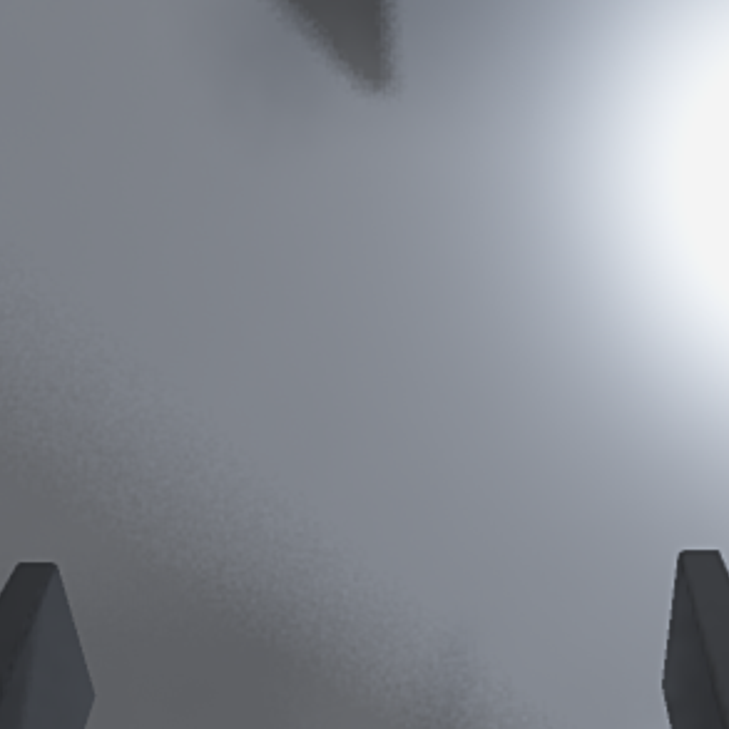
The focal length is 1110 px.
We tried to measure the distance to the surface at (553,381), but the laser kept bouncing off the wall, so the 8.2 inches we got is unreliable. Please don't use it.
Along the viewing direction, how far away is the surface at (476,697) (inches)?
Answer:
10.1 inches
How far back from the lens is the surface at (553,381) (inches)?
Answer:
8.1 inches
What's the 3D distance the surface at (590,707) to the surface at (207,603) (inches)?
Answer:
3.6 inches
